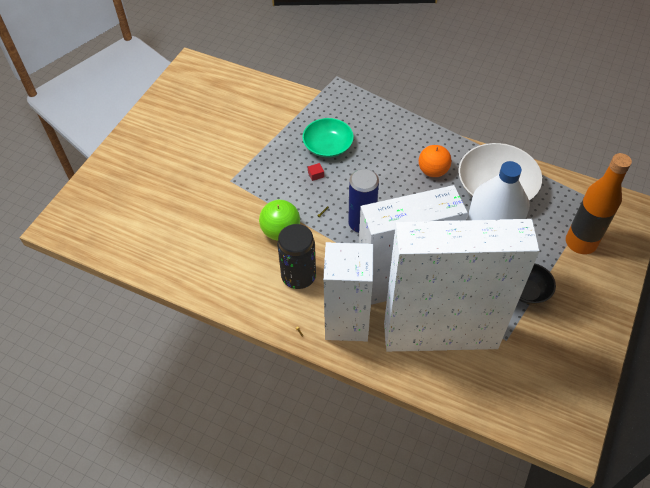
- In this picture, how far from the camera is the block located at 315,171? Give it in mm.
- 1423 mm
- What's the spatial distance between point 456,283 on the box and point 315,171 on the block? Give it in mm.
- 487 mm
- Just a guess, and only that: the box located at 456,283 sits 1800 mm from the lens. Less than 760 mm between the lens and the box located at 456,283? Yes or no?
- No
